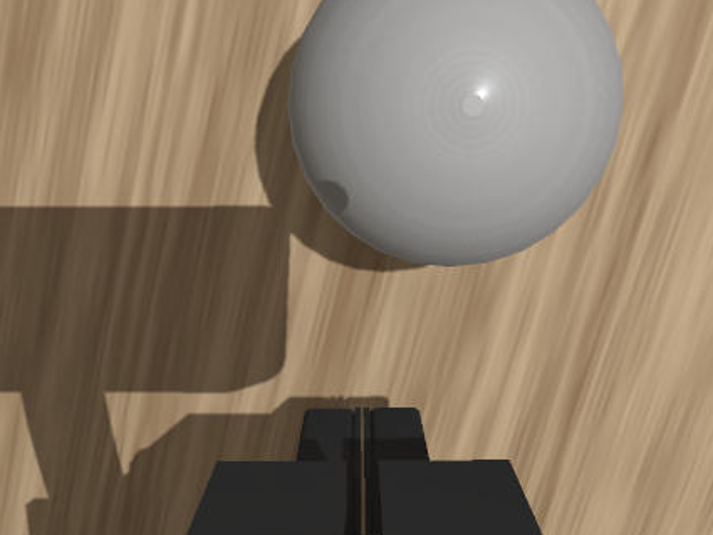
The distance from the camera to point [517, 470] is 16.9 cm.
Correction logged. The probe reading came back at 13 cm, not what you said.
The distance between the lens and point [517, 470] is 13 cm.
